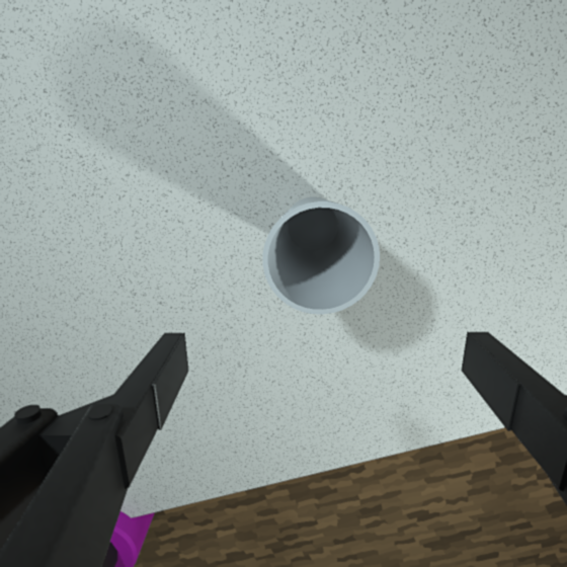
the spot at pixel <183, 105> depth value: 28.6 centimetres
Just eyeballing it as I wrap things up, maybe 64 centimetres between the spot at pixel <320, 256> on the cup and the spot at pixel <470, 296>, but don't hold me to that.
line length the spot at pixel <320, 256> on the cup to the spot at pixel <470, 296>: 13.6 centimetres
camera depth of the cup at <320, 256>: 30.2 centimetres
